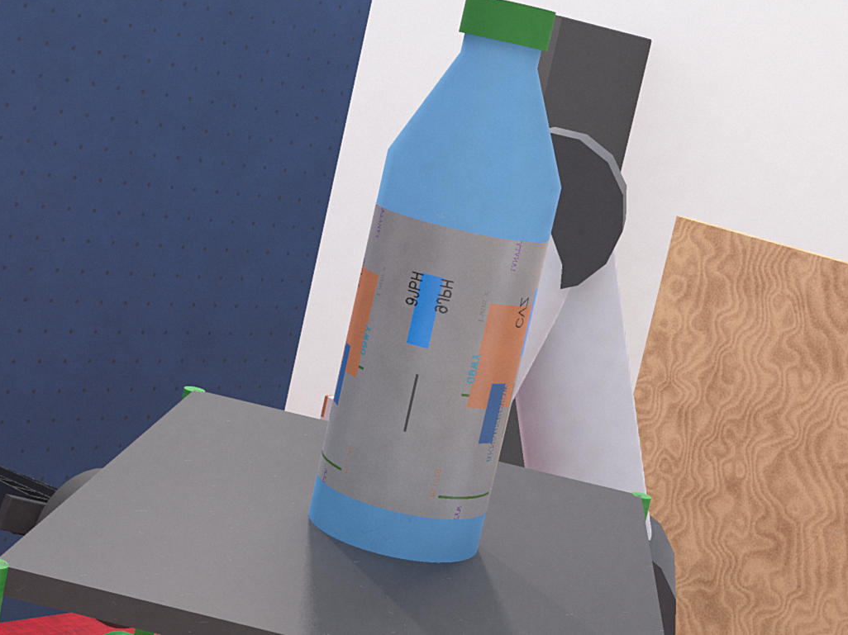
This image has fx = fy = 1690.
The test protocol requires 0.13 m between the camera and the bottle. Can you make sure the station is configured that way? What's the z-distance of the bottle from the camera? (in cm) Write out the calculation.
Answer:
Real size ≈ 18.3 cm
Edges: (388, 555), (511, 2)
Size in the image = √((511 - 388)² + (555 - 2)²) = 567 px
Depth = focal length · real size / size in the image = 1690 · 18.3 / 567 = 54.5 cm
